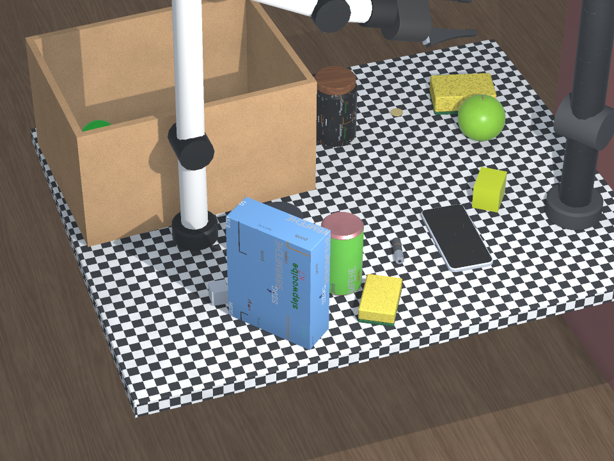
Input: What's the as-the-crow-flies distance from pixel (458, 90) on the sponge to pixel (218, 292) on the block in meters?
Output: 0.7
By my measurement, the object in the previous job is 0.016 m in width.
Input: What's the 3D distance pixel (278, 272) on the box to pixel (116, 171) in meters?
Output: 0.3
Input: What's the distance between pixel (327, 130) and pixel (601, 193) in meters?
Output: 0.5
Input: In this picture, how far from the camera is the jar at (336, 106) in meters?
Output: 2.9
